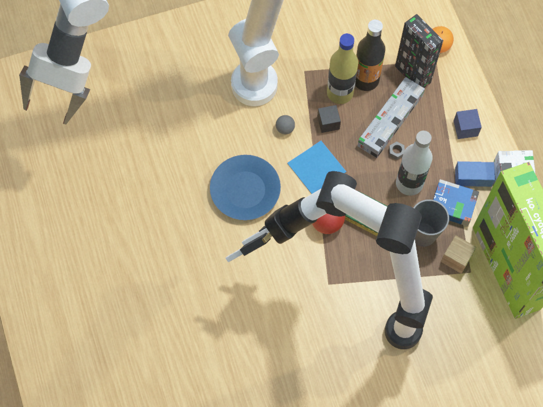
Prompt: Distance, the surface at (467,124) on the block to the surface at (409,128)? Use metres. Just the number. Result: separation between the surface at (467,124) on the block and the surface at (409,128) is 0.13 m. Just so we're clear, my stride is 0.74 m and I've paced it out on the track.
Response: 0.13

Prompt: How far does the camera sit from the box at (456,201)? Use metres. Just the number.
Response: 2.35

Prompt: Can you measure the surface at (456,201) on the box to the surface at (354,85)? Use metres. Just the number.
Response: 0.34

